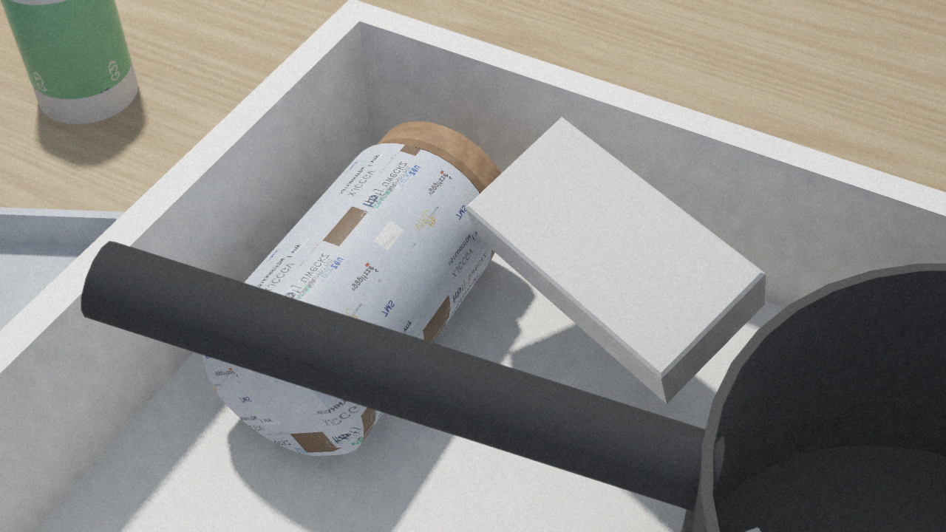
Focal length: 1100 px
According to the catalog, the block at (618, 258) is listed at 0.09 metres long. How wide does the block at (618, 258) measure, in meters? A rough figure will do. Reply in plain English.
0.05 metres wide.
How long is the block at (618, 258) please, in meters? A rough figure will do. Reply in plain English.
0.09 metres end to end.
